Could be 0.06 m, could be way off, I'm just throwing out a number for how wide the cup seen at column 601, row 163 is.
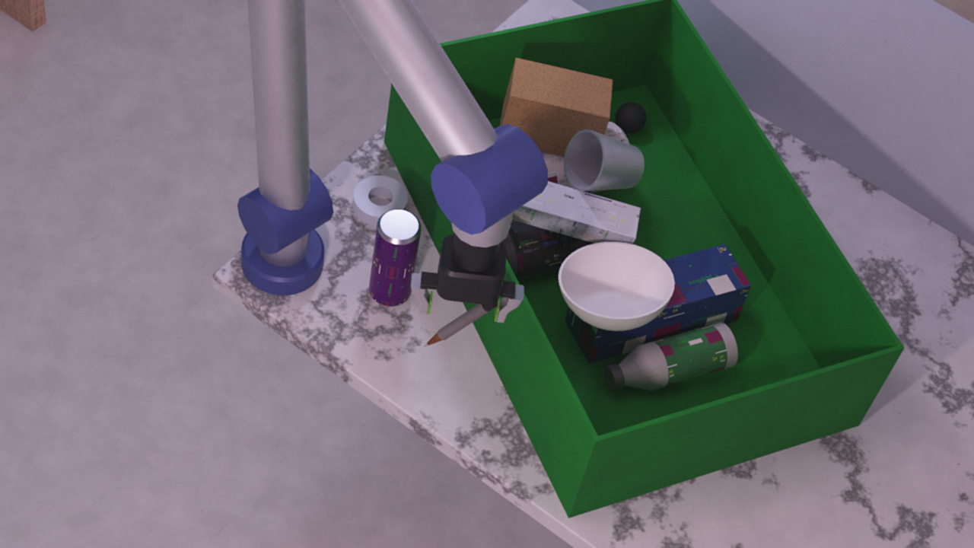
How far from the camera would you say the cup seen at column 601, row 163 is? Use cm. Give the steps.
True size: about 6.5 cm
Edges: (604, 135), (604, 189)
Size in pixels = 189 - 135 = 54 px
Focal length: about 1670 px
Depth = focal length * true size / size in pixels = 1670 * 6.5 / 54 = 201.0 cm
